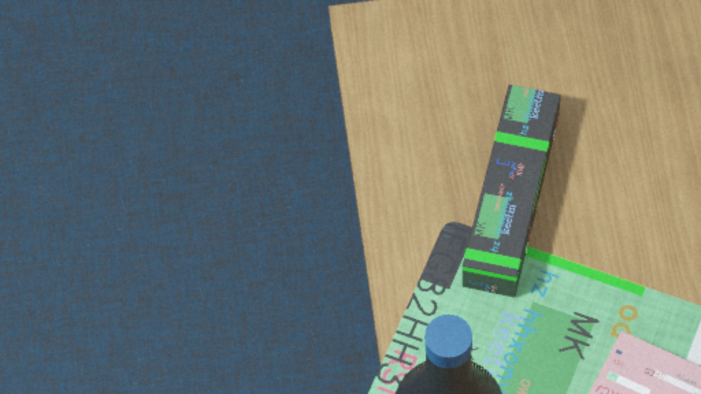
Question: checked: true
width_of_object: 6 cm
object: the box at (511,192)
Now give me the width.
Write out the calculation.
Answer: True size = 6.0 cm (your figure)
There's nothing to calculate: the width is 6.0 cm.
